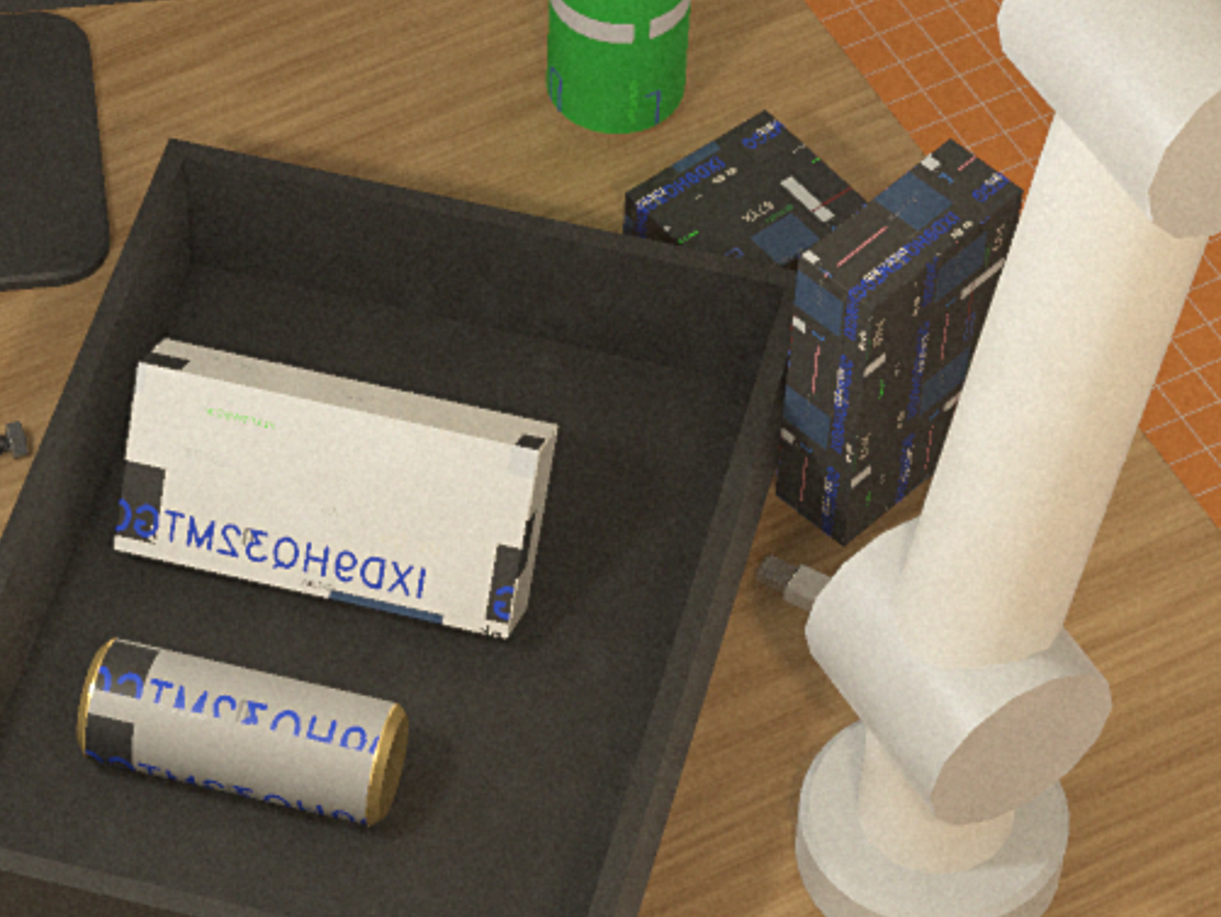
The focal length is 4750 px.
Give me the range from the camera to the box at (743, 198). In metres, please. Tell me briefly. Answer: That's 2.2 m.
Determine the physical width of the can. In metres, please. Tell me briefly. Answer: That'd be about 0.05 m.
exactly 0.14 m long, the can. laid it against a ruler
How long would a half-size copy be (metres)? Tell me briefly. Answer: That would be 0.07 m.
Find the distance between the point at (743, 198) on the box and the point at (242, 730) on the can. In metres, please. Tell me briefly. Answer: I get 0.4 m.
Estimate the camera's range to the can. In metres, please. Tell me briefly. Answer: The depth is 2.03 m.
